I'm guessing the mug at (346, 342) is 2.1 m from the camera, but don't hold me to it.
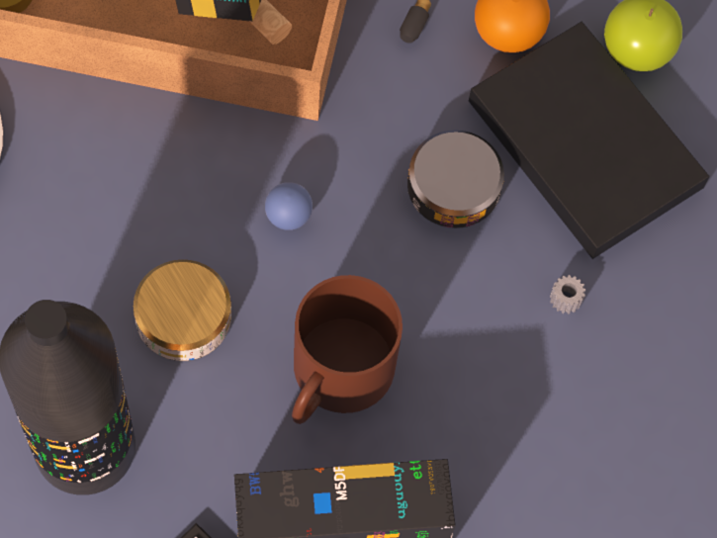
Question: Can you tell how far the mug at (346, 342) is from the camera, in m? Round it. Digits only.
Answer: 1.7

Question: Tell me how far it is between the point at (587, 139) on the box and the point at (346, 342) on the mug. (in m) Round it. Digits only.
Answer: 0.3

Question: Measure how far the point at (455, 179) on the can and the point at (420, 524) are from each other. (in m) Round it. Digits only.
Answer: 0.3

